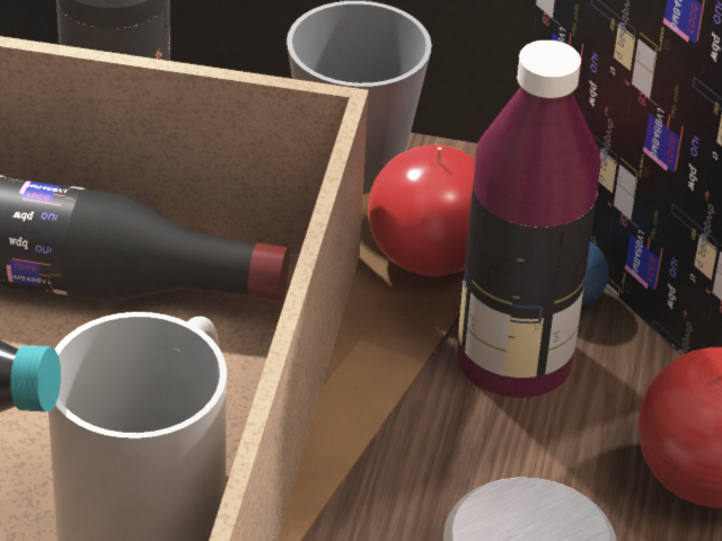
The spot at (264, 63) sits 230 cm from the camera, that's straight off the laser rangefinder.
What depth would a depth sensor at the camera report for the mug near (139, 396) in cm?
152.7 cm
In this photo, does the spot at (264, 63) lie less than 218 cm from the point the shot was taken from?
no
